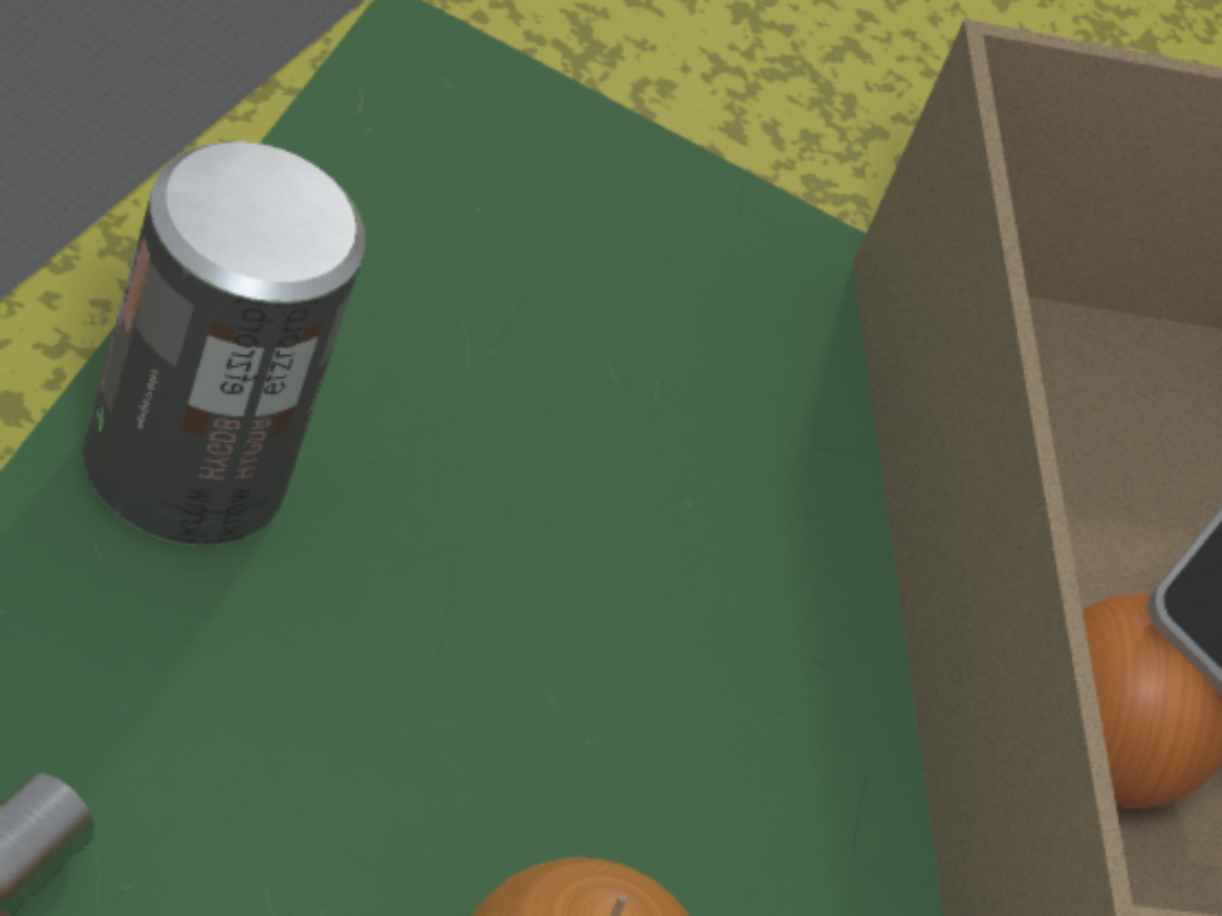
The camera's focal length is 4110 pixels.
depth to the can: 1.24 m.
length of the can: 0.13 m.
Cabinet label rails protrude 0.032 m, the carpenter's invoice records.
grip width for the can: 0.06 m.
